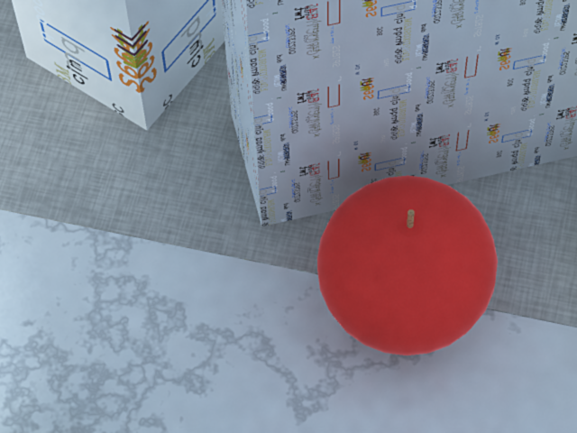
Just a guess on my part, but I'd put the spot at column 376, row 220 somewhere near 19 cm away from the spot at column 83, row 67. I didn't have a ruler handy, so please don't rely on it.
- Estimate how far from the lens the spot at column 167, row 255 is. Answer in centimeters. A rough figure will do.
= 77
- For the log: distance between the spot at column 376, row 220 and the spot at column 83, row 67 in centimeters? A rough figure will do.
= 17
